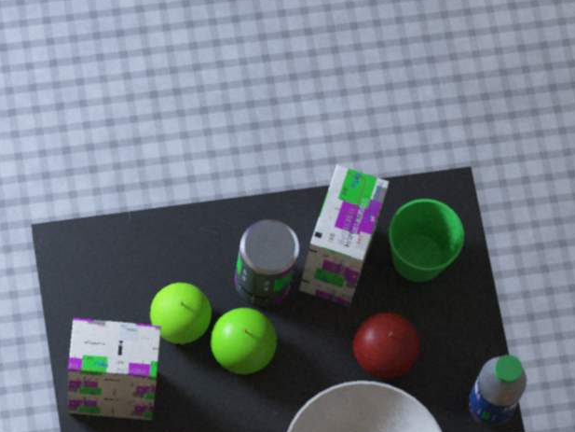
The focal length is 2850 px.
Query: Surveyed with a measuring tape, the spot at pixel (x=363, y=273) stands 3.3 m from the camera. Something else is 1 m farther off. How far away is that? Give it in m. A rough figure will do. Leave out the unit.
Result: 4.3
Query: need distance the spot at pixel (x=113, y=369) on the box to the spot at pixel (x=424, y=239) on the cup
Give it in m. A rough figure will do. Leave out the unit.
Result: 0.4
